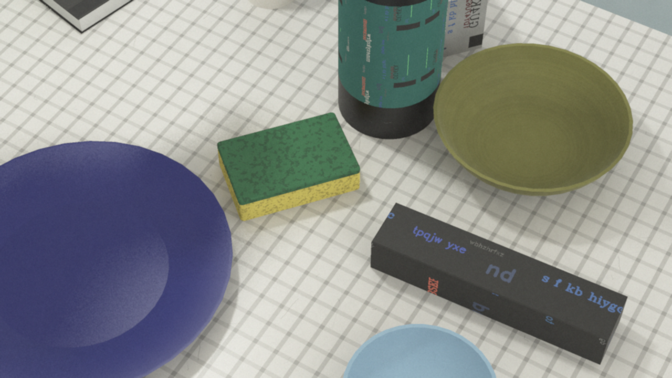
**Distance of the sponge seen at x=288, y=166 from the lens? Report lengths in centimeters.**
about 102.2 cm

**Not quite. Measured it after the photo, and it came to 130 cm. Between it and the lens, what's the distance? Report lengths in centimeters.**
130 cm

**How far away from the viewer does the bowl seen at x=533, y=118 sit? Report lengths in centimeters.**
about 138.1 cm

